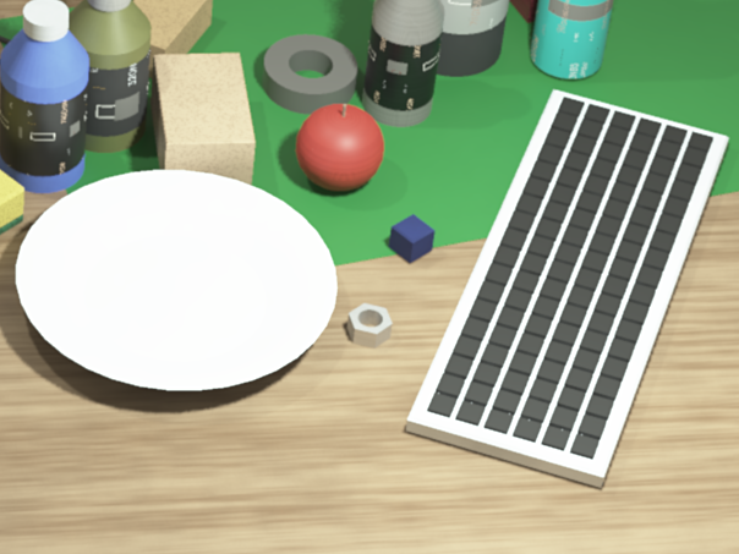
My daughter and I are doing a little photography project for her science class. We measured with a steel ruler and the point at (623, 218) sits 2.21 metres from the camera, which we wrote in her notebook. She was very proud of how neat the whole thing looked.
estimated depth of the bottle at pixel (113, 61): 2.18 metres
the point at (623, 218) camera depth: 2.21 metres
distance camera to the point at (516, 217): 2.2 metres
